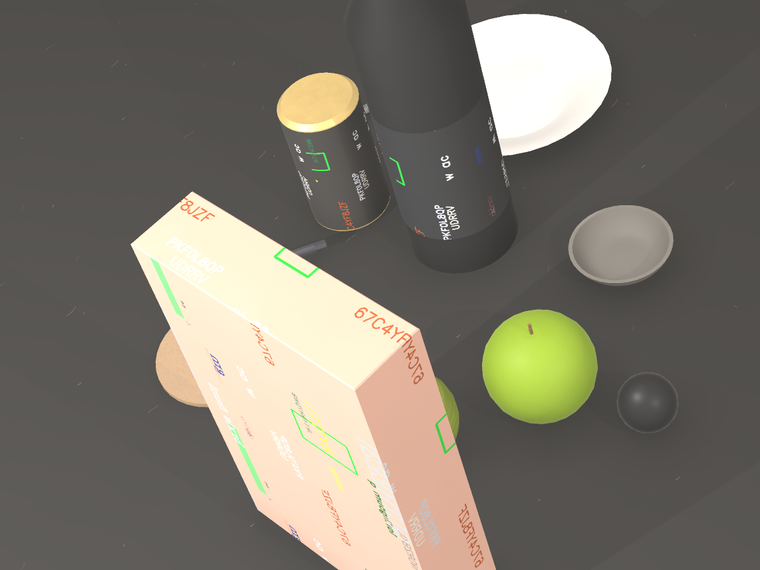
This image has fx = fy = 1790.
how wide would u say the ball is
42 millimetres
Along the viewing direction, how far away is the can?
1392 millimetres
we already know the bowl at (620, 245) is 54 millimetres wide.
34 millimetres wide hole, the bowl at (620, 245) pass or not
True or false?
false
